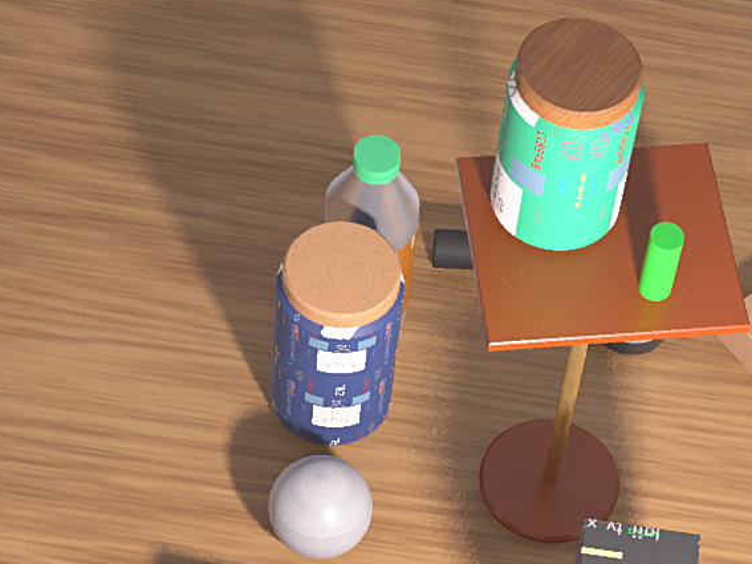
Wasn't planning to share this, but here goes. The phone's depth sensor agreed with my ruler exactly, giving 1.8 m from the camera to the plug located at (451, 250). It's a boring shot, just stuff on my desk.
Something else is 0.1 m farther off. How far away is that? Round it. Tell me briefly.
That comes to 1.9 m.
